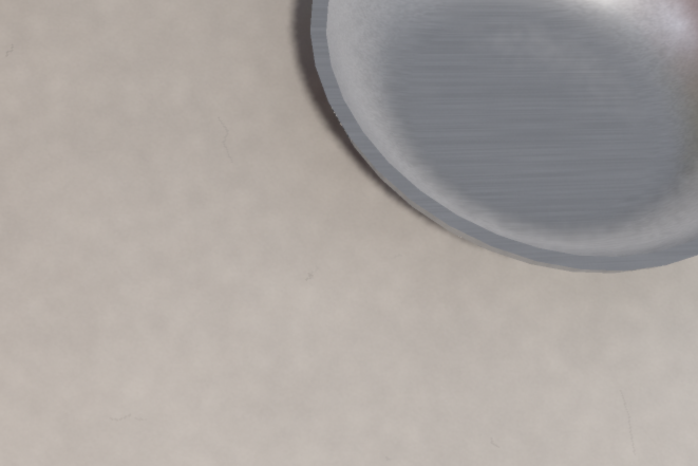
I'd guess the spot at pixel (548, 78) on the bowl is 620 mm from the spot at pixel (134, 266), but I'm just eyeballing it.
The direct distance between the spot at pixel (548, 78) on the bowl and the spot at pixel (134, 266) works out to 96 mm.
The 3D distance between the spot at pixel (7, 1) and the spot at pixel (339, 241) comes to 78 mm.
